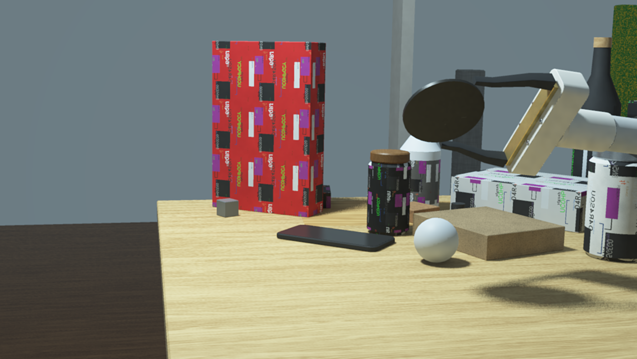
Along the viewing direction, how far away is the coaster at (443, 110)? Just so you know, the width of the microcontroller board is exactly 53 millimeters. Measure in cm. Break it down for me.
Real size ~ 9.2 cm
Endpoints: (404, 123), (482, 97)
Size in pixels = sqrt((482 - 404)**2 + (123 - 97)**2) = 82 px
Focal length ~ 810 px
Distance = focal length * real size / size in pixels = 810 * 9.2 / 82 = 90.9 cm
